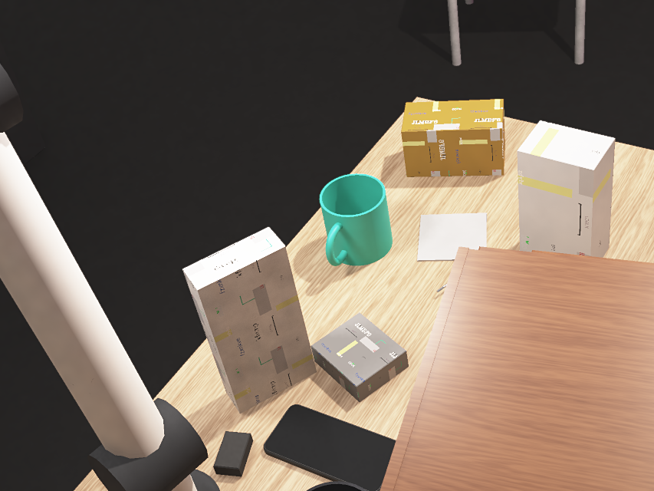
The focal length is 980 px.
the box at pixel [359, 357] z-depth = 1.108 m
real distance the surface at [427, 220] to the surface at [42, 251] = 0.634 m
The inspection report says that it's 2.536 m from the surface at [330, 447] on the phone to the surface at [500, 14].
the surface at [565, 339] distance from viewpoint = 0.491 m
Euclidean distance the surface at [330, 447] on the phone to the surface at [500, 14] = 2.536 m
